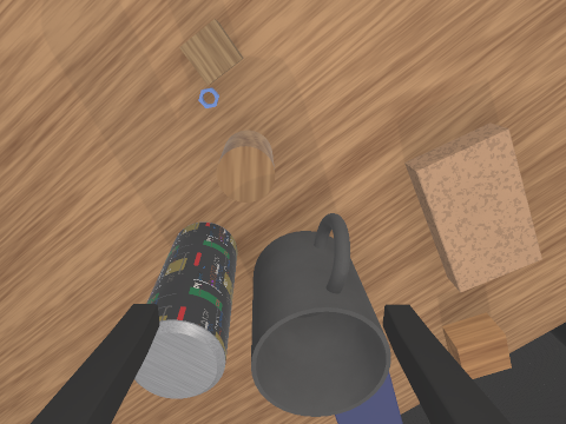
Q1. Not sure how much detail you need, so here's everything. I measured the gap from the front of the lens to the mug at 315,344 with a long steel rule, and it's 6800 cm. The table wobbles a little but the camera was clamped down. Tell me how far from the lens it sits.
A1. I think there's been a mix-up: it looks like 32 cm, not 6800 cm.

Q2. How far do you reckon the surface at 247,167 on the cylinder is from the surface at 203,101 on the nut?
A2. 7 cm

